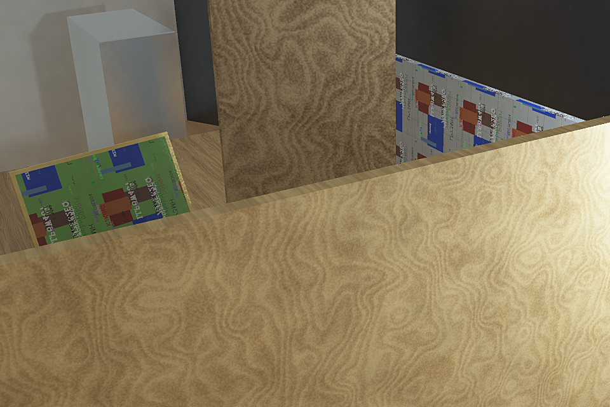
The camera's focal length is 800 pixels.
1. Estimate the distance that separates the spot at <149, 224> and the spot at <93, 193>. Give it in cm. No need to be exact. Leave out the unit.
94
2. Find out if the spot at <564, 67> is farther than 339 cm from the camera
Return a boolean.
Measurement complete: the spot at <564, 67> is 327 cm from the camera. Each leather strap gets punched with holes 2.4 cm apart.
false
